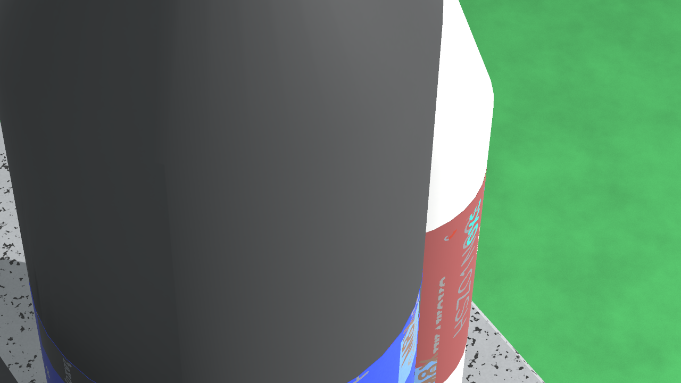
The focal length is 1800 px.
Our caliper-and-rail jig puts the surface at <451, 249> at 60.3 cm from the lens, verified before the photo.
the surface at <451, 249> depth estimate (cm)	60.3
